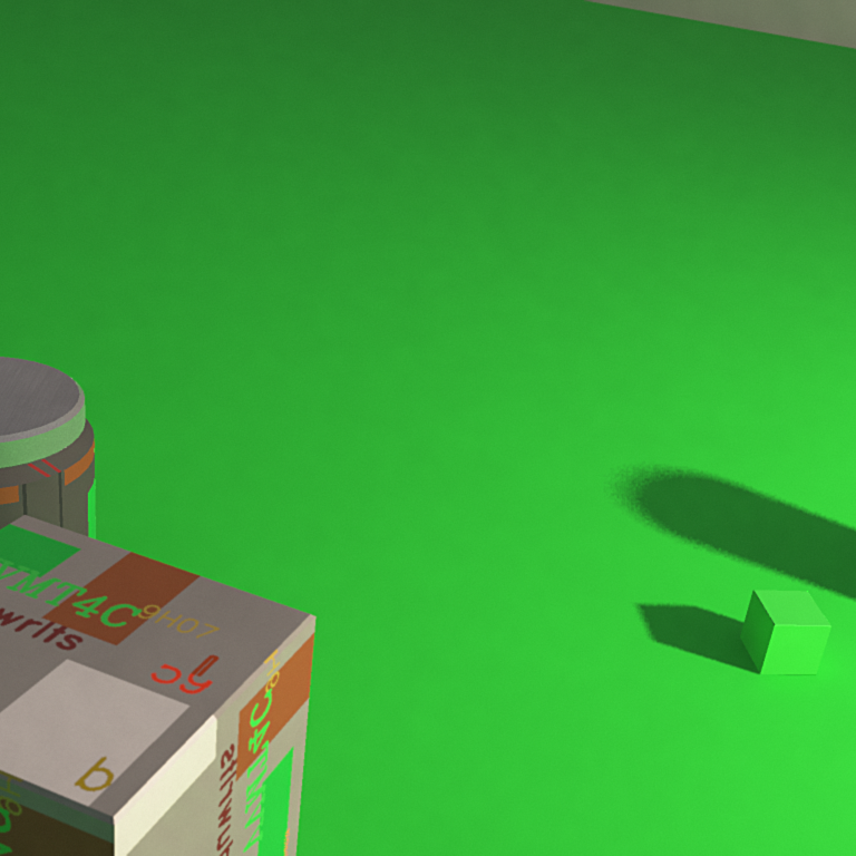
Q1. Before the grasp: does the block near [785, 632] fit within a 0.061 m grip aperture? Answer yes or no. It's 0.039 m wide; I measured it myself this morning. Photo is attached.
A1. Yes

